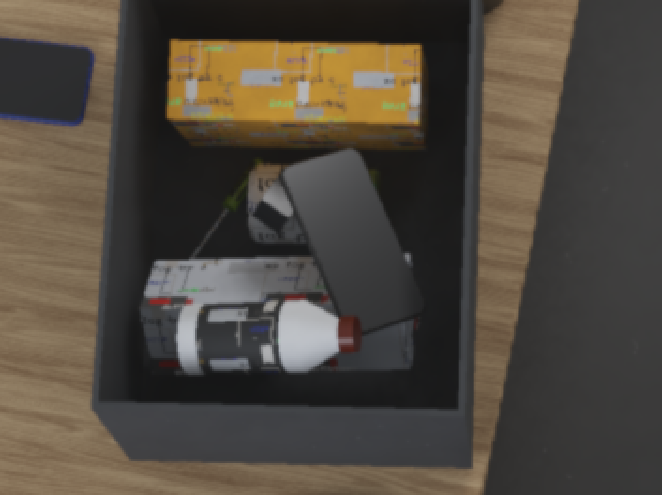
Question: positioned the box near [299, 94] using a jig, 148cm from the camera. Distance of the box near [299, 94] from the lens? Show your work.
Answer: Distance from the camera ≈ 148.0 cm (as stated)
So the depth is 148.0 cm.
